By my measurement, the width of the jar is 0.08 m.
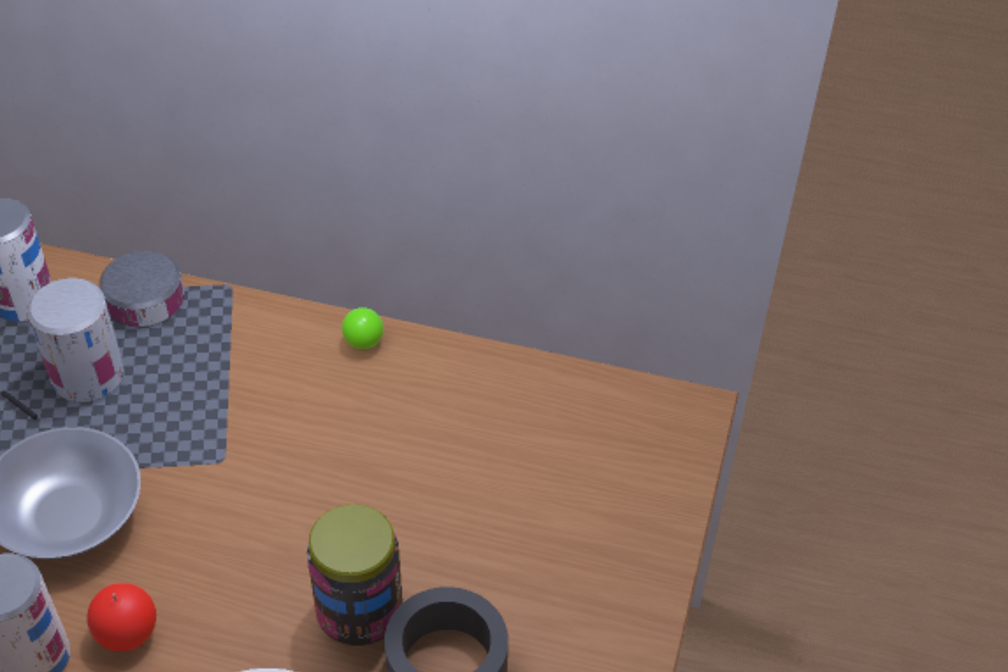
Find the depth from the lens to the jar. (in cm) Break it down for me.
Physical size ≈ 8.0 cm (as stated)
Edge pixels: (310, 577), (400, 571)
Apparent size = √((400 − 310)² + (577 − 571)²) = 90 px
Focal length ≈ 1490 px
Depth = focal length × physical size / apparent size = 1490 × 8.0 / 90 = 132.4 cm
